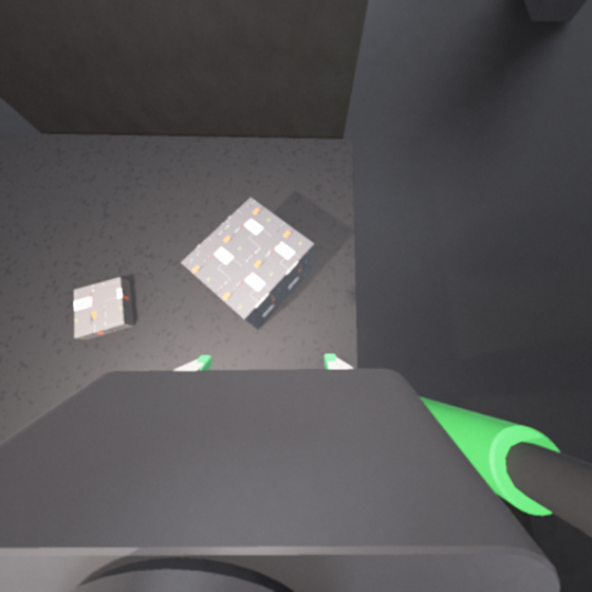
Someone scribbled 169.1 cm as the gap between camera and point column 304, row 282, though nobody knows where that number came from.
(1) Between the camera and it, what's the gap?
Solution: Approximately 36.1 cm
